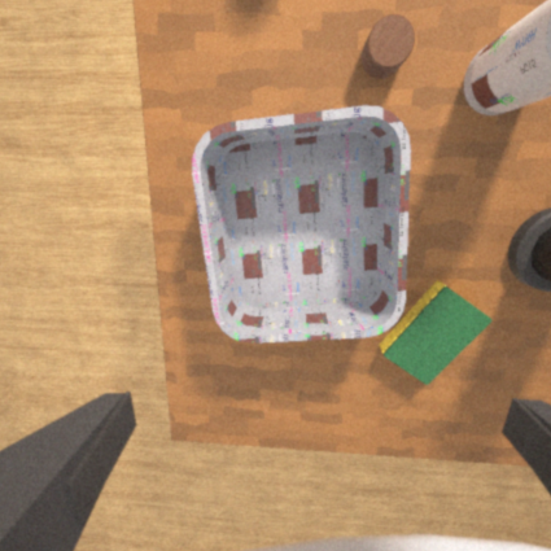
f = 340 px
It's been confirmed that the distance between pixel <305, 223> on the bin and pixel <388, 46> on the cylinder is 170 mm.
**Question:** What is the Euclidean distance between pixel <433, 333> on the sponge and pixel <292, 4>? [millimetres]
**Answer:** It comes to 358 mm.

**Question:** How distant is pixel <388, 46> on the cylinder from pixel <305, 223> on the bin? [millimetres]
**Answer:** 170 mm, going by the figure you gave.

